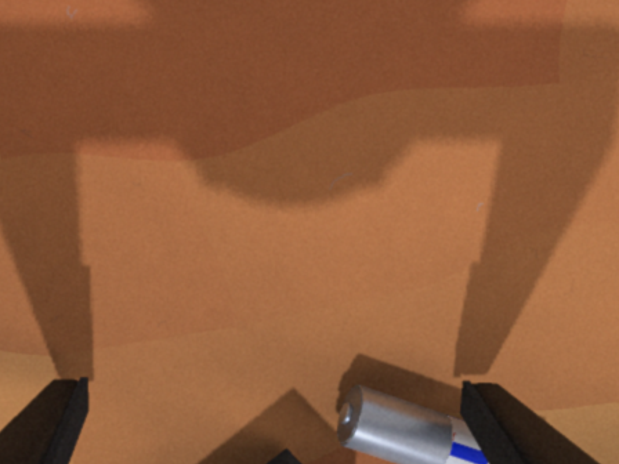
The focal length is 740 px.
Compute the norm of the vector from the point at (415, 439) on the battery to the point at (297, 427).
0.029 meters
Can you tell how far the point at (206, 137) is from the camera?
0.161 meters
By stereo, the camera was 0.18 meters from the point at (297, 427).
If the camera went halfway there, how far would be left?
0.09 meters
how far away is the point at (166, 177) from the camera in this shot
0.158 meters
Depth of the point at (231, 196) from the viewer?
0.161 meters
